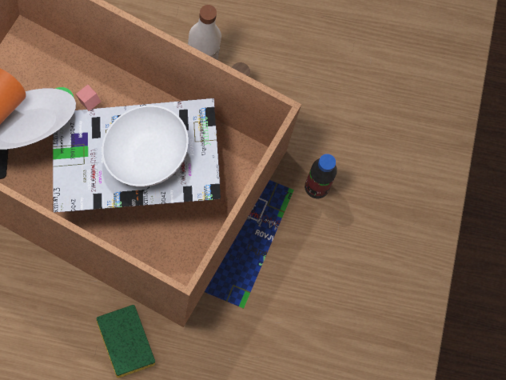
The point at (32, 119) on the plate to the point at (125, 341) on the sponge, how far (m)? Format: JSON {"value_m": 0.44}
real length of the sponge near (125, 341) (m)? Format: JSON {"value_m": 0.12}
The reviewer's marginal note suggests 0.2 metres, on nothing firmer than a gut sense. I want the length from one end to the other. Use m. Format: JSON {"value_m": 0.12}
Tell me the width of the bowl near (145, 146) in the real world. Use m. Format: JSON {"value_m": 0.15}
